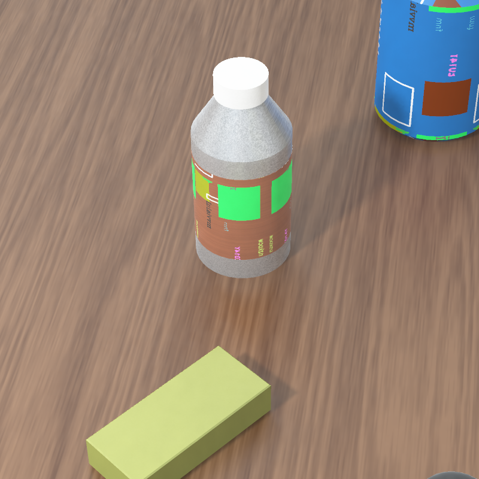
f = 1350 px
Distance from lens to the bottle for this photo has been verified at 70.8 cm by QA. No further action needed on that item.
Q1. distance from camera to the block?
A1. 65.9 cm.

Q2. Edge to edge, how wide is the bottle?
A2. 5.3 cm.

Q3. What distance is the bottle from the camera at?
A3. 70.8 cm.

